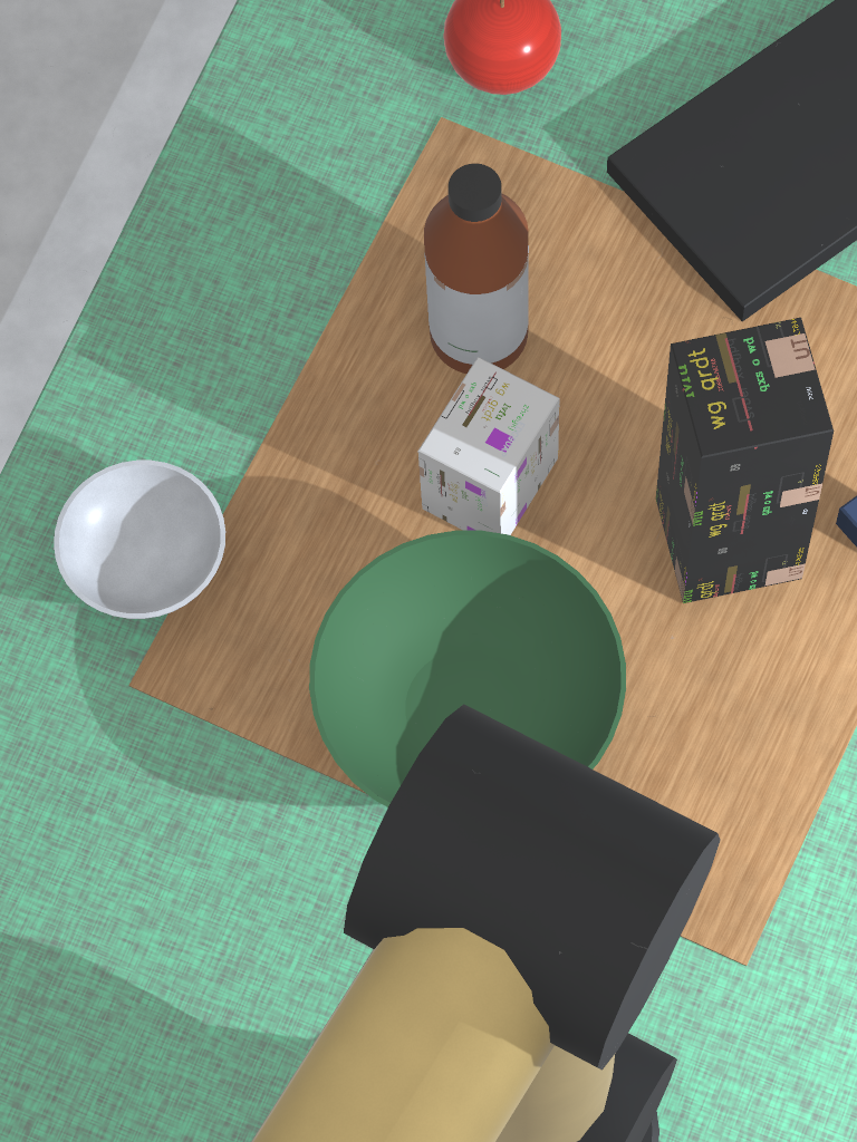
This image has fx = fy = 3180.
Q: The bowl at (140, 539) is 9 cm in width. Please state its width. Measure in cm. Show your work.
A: Real span ≈ 9.0 cm, as given
There's nothing to calculate: the width is 9.0 cm.
